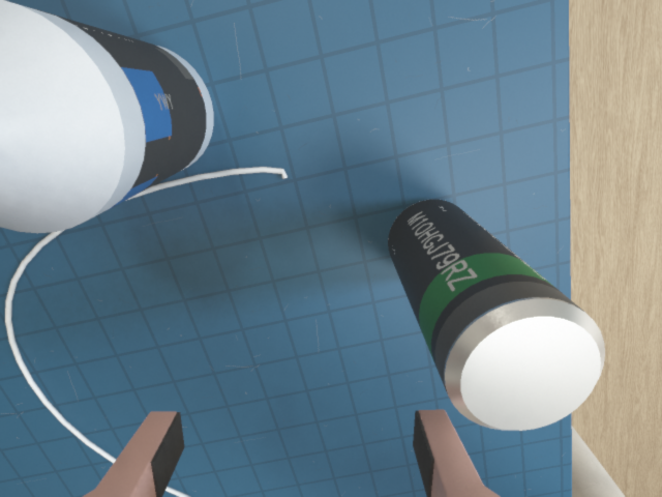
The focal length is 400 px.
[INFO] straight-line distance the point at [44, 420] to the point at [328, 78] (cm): 32
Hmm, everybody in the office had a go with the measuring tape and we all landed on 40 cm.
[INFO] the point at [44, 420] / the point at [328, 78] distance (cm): 40
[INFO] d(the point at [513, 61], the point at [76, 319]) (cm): 39
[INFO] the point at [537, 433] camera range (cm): 39
